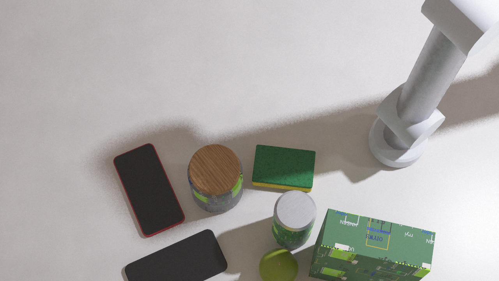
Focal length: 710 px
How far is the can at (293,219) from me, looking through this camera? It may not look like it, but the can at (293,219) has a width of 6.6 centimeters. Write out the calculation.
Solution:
Physical span ≈ 6.6 cm (given)
Edges: (273, 215), (313, 223)
Span in pixels = sqrt((313 - 273)^2 + (223 - 215)^2) = 41 px
Depth = focal length * physical span / span in pixels = 710 * 6.6 / 41 = 114.3 cm
